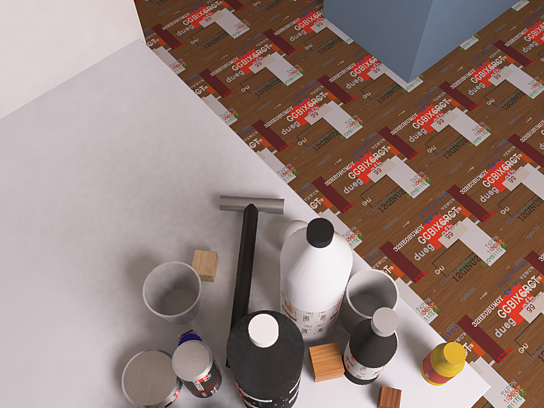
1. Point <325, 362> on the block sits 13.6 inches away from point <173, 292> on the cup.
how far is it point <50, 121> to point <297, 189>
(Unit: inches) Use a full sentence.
The 3D distance between point <50, 121> and point <297, 189> comes to 47.3 inches.
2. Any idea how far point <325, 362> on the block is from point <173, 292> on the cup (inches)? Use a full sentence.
As the crow flies, point <325, 362> on the block to point <173, 292> on the cup is 13.6 inches.
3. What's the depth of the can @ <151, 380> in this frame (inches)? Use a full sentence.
The can @ <151, 380> has a depth from the camera of 40.7 inches.
